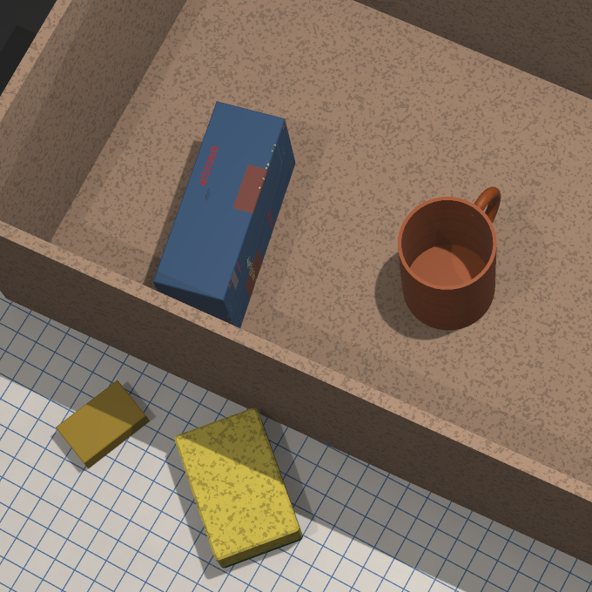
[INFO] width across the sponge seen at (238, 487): 7 cm
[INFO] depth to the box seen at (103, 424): 153 cm
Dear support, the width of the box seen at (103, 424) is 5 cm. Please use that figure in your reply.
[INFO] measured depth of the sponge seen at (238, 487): 163 cm
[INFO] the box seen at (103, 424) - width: 5 cm
